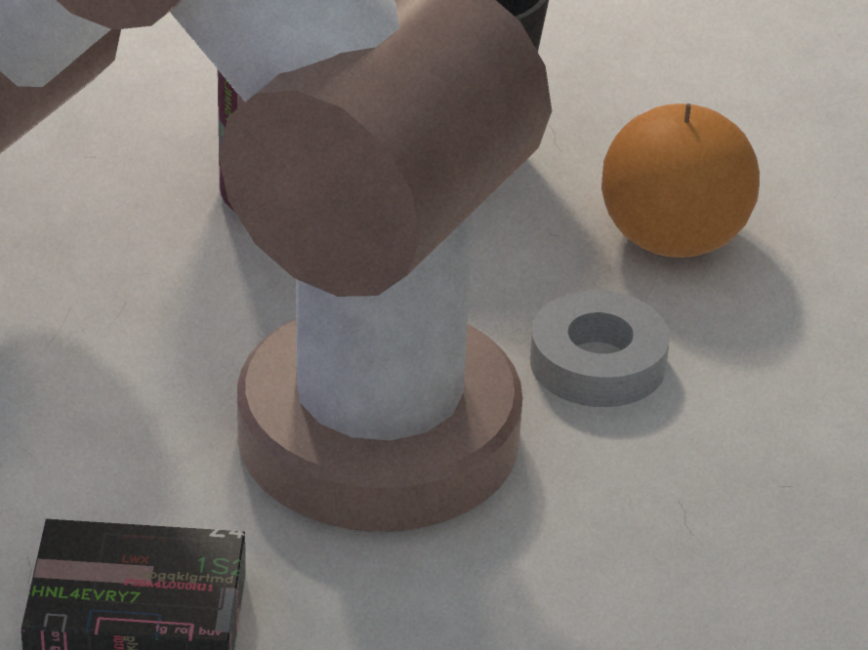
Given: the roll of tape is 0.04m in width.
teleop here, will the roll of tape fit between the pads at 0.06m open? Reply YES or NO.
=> YES
